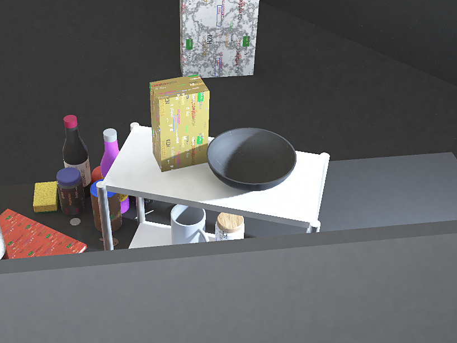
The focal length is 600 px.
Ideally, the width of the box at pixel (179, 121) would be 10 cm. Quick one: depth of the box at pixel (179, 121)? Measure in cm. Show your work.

Actual size ≈ 10.5 cm
Endpoints: (152, 124), (208, 121)
Apparent size = sqrt((208 - 152)^2 + (124 - 121)^2) = 56 px
Distance = focal length * actual size / apparent size = 600 * 10.5 / 56 = 112.5 cm
